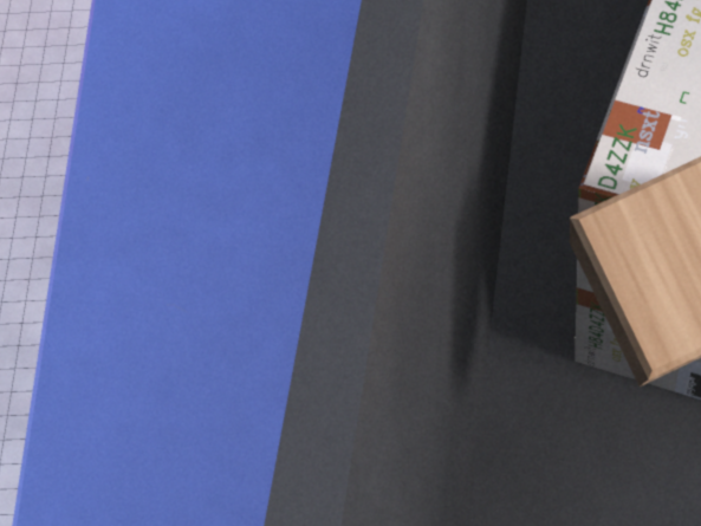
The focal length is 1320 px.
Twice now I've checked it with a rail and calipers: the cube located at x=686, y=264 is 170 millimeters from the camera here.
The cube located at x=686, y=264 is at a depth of 170 millimeters.
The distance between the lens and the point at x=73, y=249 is 288 millimeters.
